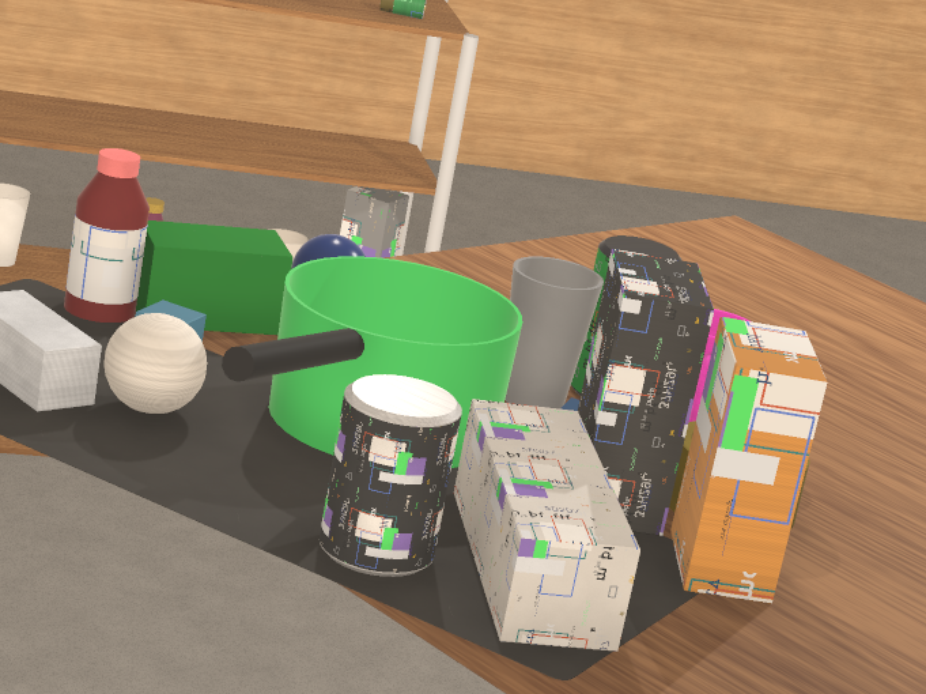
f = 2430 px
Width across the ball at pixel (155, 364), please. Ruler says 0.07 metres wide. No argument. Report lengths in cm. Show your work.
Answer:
True size ≈ 7.0 cm (your figure)
Answer: 7.0 cm
